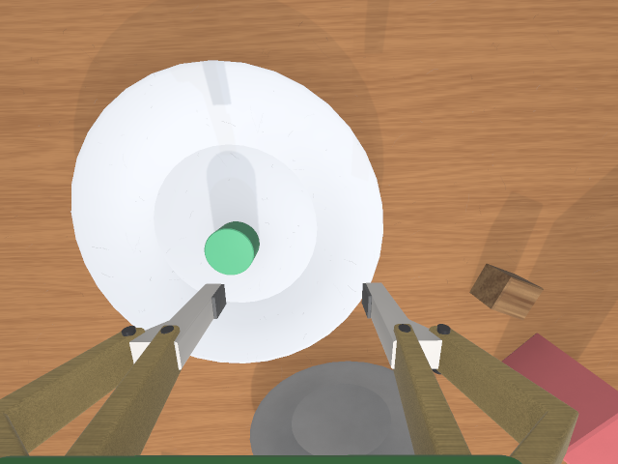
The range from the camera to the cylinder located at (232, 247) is 6.8in.
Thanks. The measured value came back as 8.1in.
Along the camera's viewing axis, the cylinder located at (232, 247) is 8.1in out.
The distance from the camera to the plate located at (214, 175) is 8.6in.
